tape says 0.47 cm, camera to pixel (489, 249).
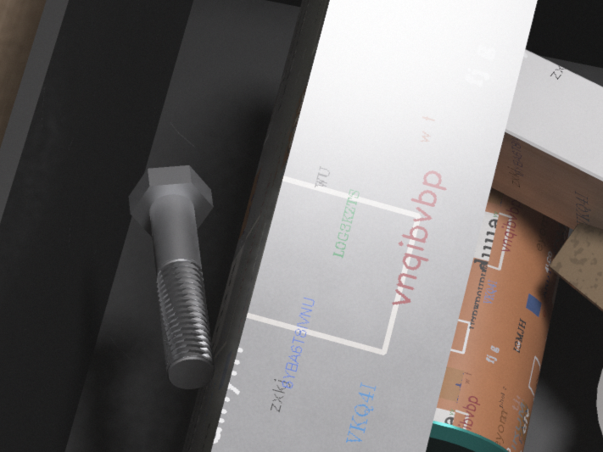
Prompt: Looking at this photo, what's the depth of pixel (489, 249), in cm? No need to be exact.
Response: Roughly 92 cm. The 0.47 cm figure must have the wrong number or unit.

